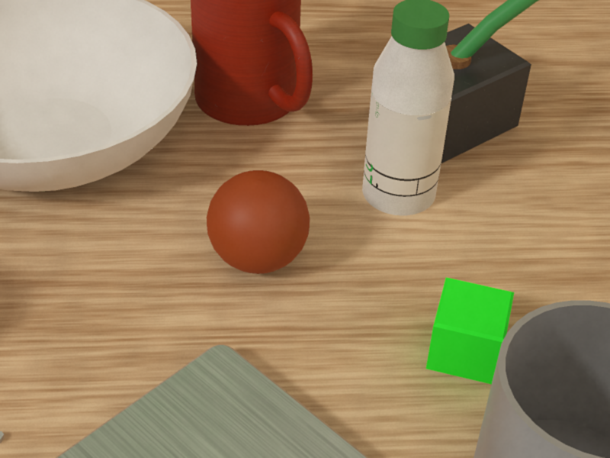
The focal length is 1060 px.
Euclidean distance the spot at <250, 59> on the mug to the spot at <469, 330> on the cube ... 23.6 centimeters
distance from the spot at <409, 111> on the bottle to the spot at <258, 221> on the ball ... 10.5 centimeters
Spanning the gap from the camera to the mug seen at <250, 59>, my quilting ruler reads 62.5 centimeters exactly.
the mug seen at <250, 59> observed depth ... 62.5 centimeters
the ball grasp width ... 5.2 centimeters
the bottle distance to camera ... 55.2 centimeters
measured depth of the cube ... 49.4 centimeters
